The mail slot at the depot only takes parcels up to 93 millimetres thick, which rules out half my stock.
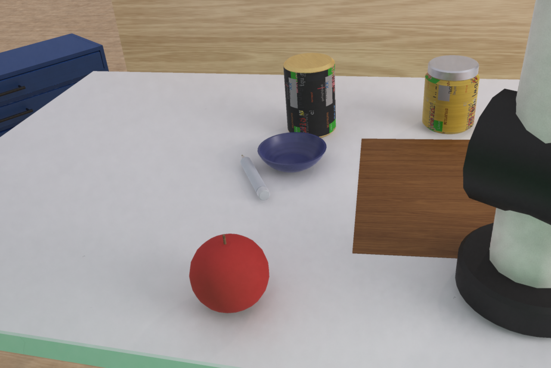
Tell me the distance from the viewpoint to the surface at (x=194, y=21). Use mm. 1214
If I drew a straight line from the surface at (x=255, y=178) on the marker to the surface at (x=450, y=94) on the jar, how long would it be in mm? 300
